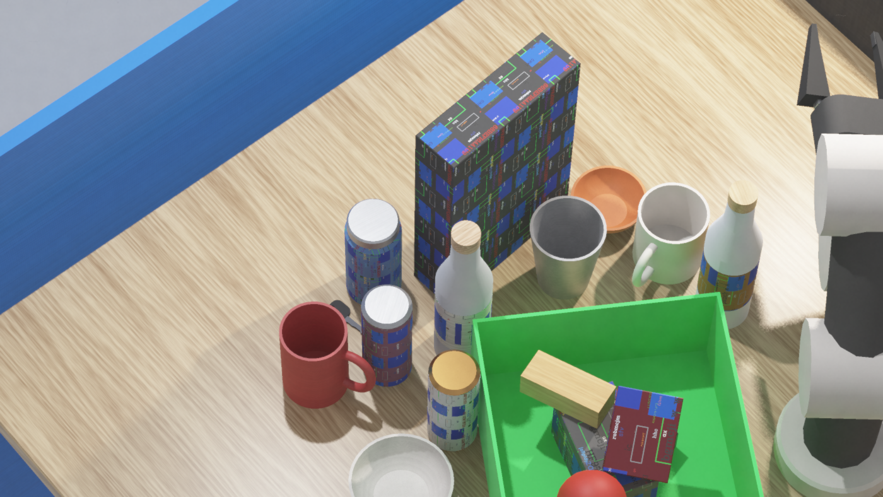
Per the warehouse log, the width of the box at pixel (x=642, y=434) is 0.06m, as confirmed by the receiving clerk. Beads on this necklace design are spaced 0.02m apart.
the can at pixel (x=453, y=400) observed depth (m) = 2.59
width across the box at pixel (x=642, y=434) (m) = 0.06
